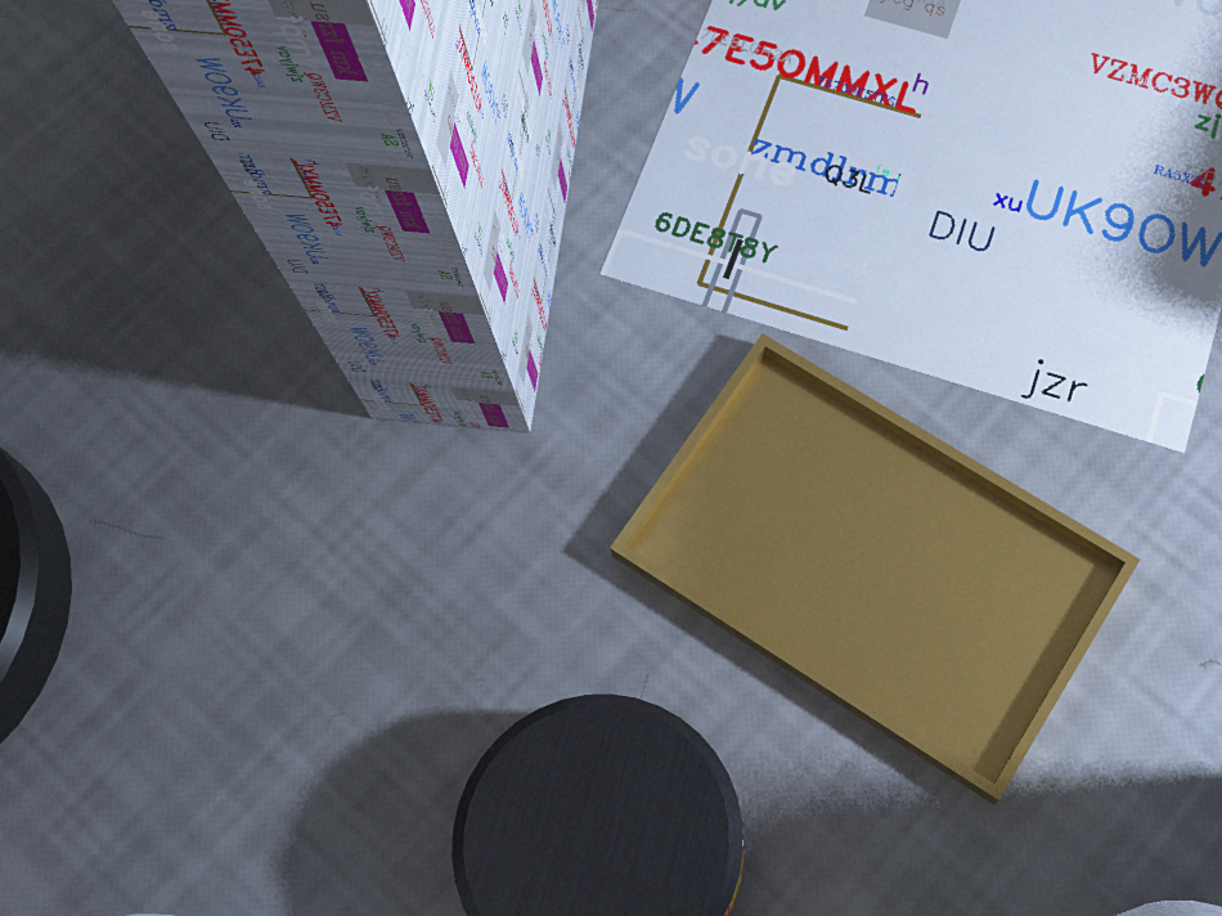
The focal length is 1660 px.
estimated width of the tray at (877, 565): 9.2 centimetres
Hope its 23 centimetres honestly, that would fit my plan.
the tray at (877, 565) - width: 9.2 centimetres
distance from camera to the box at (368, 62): 35.2 centimetres
